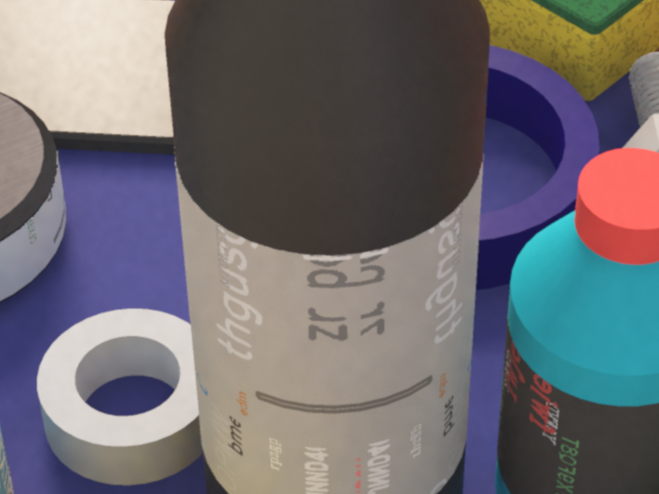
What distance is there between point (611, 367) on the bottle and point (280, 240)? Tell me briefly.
approx 106 mm
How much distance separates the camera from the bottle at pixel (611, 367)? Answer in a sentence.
The camera is 522 mm from the bottle at pixel (611, 367).
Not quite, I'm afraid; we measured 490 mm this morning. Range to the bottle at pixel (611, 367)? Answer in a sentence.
The depth is 490 mm.
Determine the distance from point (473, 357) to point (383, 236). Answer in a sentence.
It comes to 172 mm.
